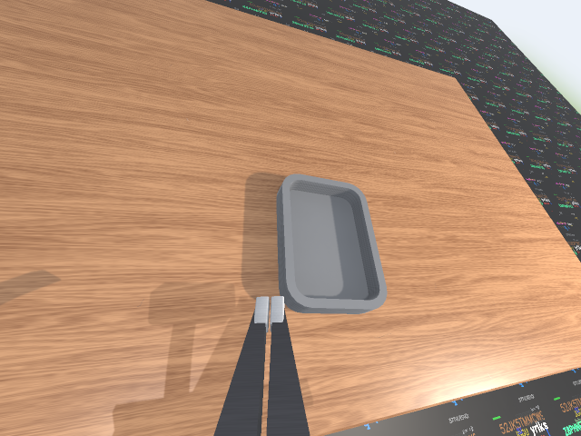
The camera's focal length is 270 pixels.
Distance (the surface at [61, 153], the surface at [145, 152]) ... 6.6 cm.
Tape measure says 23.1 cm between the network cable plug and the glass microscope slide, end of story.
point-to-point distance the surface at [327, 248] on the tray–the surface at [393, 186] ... 15.4 cm.
